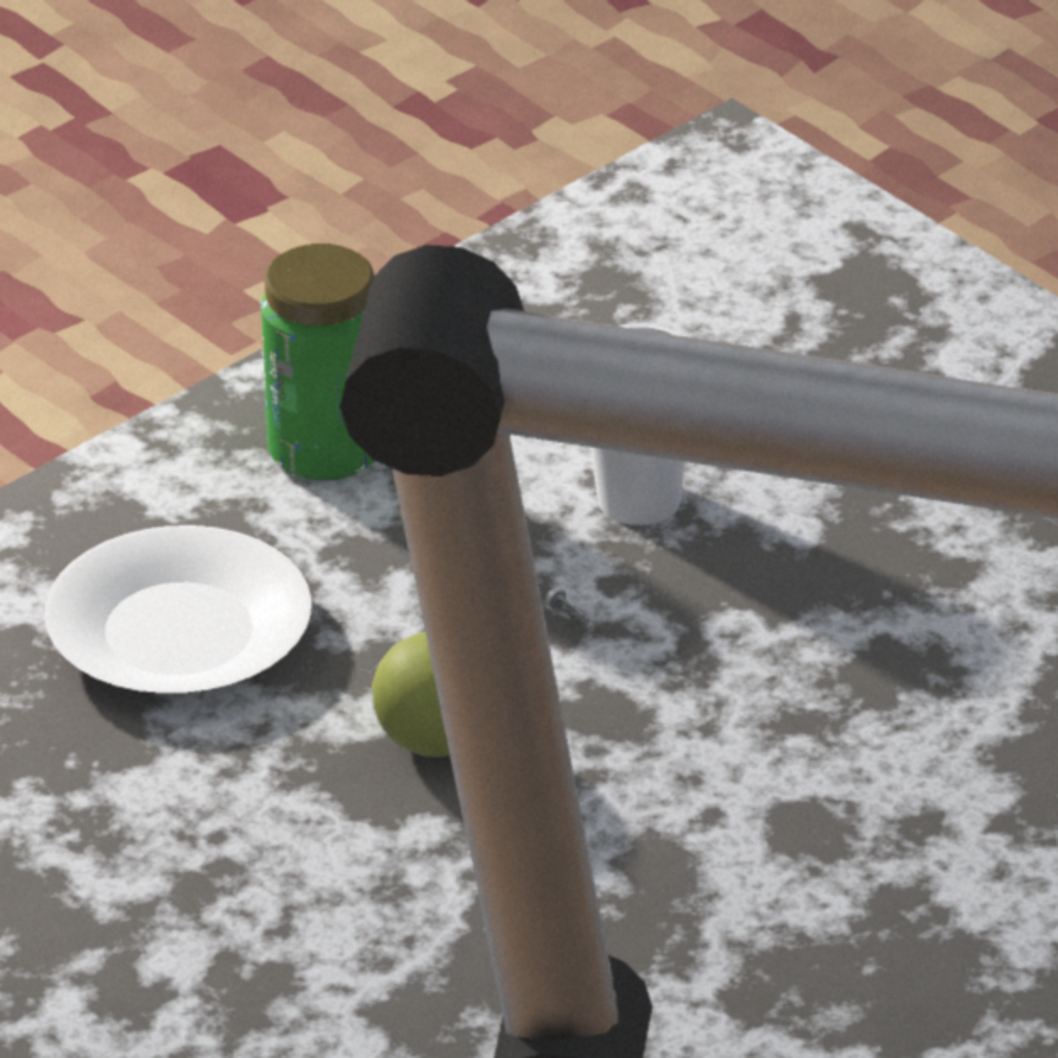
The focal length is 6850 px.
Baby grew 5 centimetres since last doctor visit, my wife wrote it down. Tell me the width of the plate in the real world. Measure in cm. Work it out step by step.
Distance ~ 370.0 cm
Edge pixels: (46, 609), (310, 609)
Size in the image = 310 - 46 = 264 px
Physical size = distance * size in the image / focal length = 370.0 * 264 / 6850 = 14.3 cm
